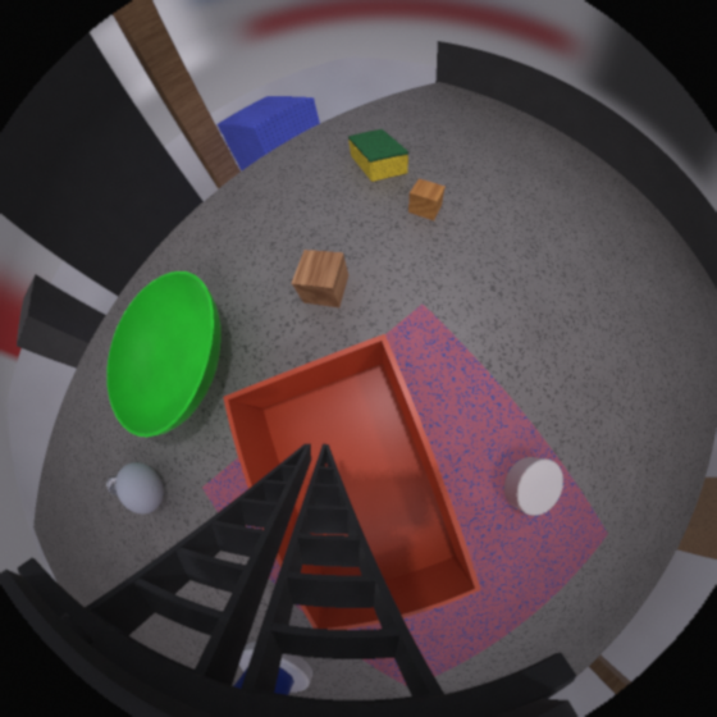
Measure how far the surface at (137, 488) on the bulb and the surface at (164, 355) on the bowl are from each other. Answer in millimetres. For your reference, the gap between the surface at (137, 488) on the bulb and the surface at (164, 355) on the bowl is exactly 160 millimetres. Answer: It's 160 millimetres, as stated.
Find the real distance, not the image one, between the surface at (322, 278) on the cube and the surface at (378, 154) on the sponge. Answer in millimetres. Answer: It comes to 206 millimetres.
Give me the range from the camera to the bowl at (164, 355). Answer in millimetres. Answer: 261 millimetres from the camera.
